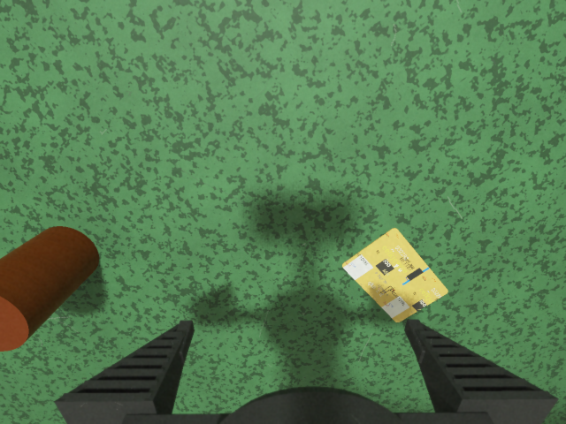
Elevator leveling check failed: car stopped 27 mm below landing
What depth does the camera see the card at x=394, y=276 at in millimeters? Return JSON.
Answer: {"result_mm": 254}
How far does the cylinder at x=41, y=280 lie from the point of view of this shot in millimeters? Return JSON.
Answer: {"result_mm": 189}
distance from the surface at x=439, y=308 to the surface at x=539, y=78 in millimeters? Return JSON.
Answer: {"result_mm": 192}
